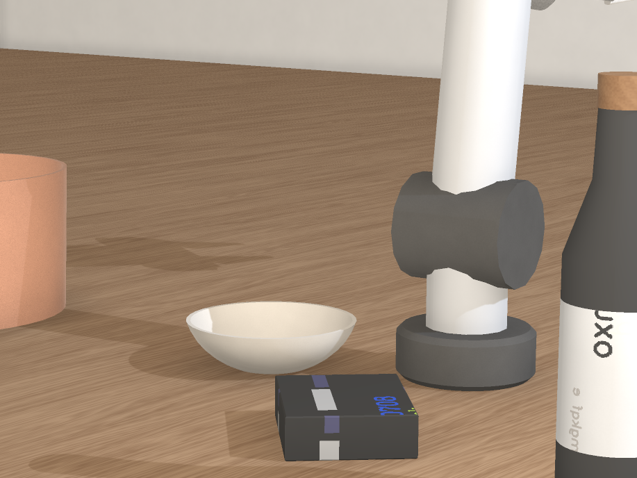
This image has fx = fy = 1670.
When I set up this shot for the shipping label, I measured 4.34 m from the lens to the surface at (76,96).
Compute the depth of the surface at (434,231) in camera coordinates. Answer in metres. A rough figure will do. The depth of the surface at (434,231) is 1.51 m.
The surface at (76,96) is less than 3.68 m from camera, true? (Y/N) N
